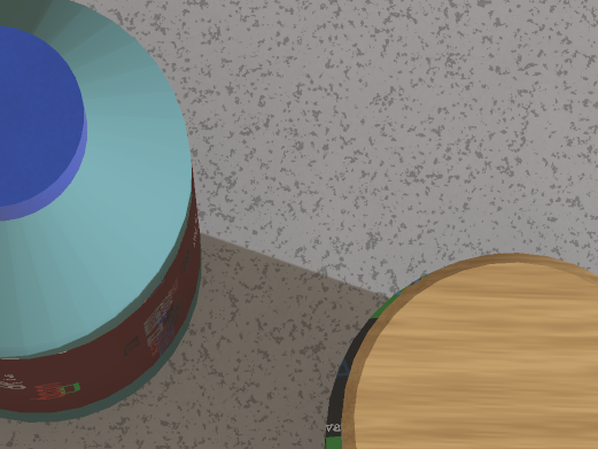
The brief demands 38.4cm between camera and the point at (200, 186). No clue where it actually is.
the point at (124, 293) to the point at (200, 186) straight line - 11.2cm.
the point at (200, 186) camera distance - 83.1cm.
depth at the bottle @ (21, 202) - 68.1cm.
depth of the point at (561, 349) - 70.7cm.
